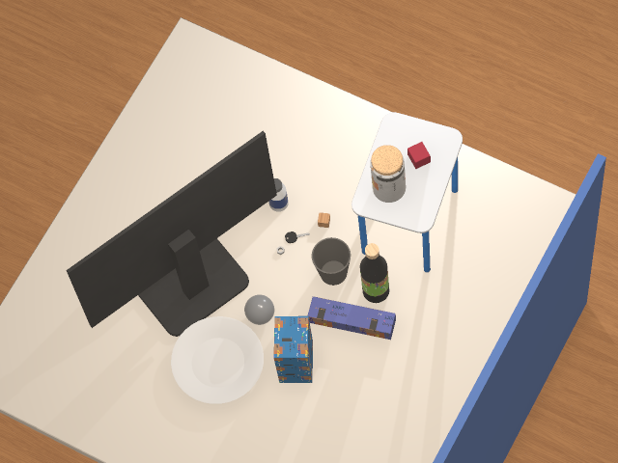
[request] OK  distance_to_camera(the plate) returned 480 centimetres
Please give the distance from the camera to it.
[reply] 480 centimetres.
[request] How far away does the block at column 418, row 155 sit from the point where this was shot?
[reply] About 465 centimetres.
